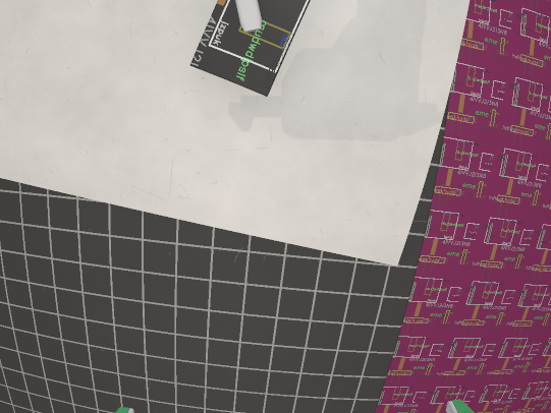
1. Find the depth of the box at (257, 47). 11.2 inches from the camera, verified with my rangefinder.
11.2 inches
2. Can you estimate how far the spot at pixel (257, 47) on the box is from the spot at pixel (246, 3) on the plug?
about 1.3 inches
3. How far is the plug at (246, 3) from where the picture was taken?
about 10.4 inches
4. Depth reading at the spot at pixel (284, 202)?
about 13.5 inches
